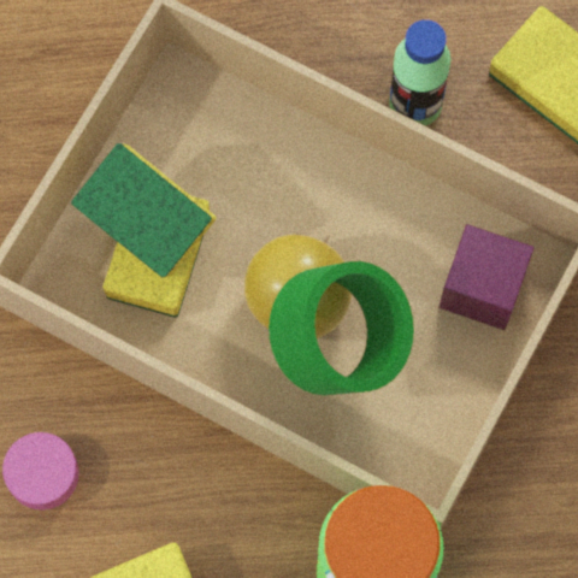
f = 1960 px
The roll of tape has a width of 0.1 m.
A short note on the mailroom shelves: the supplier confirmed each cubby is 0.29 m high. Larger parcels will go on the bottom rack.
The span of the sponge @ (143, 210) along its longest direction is 0.09 m.
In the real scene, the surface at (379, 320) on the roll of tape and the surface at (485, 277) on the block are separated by 0.09 m, point to point.
